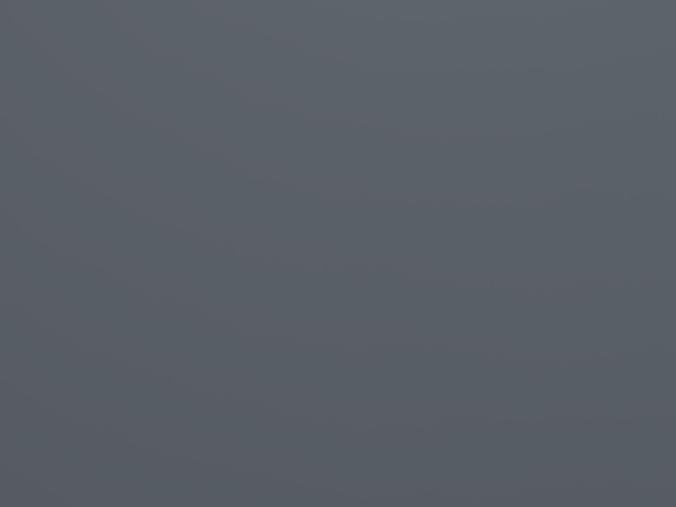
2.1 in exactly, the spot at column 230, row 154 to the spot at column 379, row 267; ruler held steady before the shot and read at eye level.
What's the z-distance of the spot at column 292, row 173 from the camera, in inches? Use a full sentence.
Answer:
Measured from the camera, the spot at column 292, row 173 is 10 in away.
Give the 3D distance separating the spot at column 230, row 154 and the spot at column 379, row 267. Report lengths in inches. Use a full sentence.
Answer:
A straight line from the spot at column 230, row 154 to the spot at column 379, row 267 would be 2.1 in long.
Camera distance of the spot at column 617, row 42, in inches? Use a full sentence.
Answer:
Measured from the camera, the spot at column 617, row 42 is 9.5 in away.
